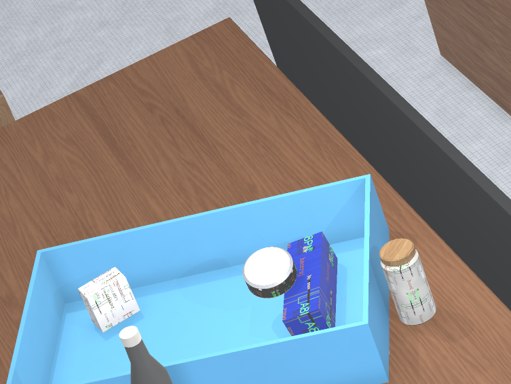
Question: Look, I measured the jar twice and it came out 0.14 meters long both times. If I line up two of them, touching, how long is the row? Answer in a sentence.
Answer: It works out to 0.28 meters.

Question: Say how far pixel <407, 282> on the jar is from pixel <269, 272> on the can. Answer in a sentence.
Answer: Pixel <407, 282> on the jar and pixel <269, 272> on the can are 0.24 meters apart.

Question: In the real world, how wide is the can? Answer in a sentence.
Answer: The span of the can from edge to edge is 0.08 meters.

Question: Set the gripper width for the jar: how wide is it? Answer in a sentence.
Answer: The span of the jar from edge to edge is 0.06 meters.

